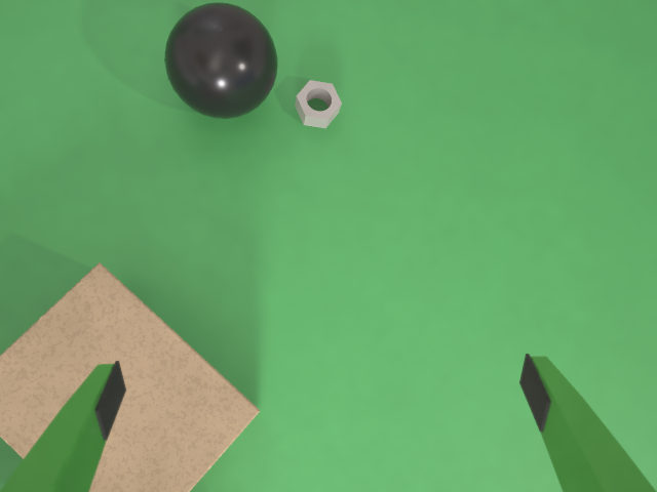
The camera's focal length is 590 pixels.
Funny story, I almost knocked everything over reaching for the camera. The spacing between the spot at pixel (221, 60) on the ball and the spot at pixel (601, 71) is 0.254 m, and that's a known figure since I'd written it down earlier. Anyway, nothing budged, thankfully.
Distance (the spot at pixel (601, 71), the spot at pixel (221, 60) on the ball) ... 0.254 m.
